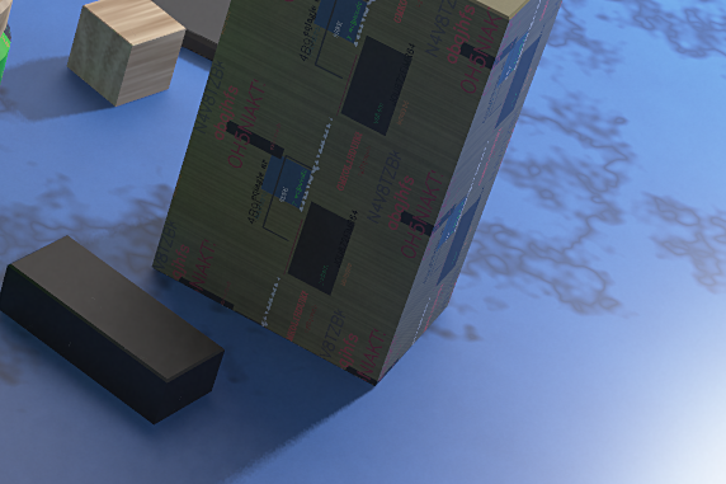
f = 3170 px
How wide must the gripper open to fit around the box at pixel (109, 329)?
1.4 in
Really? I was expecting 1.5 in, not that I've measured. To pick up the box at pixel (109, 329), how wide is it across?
1.4 in
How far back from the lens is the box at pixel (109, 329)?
42.6 in
